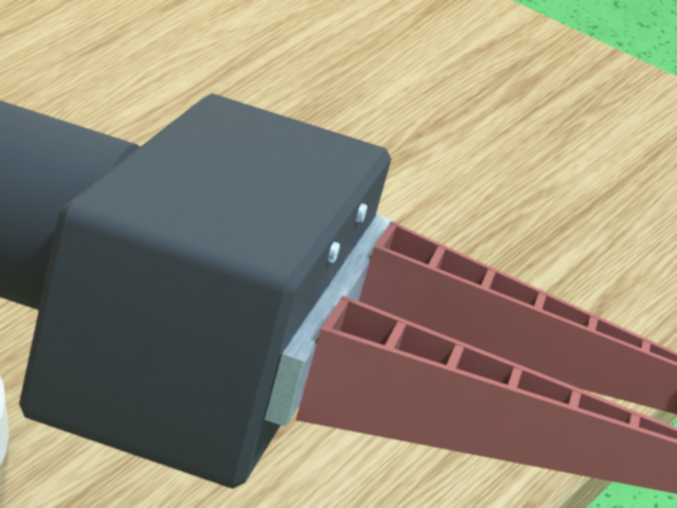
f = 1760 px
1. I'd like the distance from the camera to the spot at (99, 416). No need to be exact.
approximately 16 in
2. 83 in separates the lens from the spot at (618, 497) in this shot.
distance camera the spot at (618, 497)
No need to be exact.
83 in
